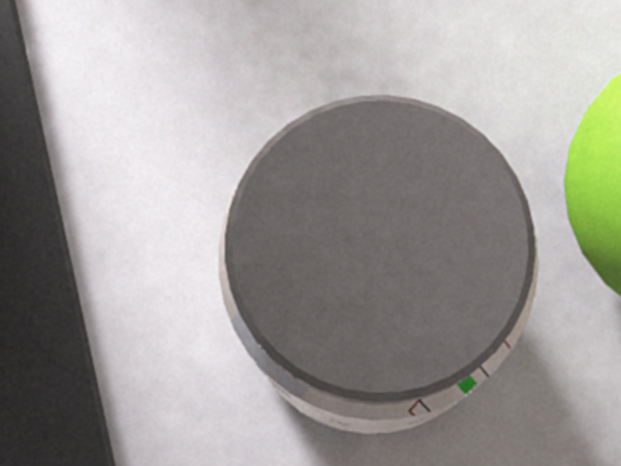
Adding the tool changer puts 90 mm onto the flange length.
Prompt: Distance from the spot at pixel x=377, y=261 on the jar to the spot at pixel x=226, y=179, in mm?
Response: 124 mm

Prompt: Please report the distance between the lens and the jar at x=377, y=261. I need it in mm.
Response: 310 mm

